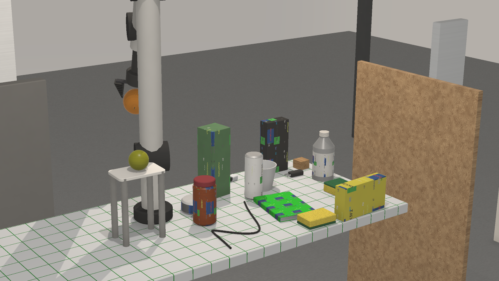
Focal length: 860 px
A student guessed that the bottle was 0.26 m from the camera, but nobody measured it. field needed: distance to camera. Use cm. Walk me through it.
True size ≈ 6.6 cm
Edges: (312, 155), (334, 156)
Apparent size = sqrt((334 - 312)^2 + (156 - 155)^2) = 22 px
Depth = focal length * true size / apparent size = 860 * 6.6 / 22 = 258.0 cm
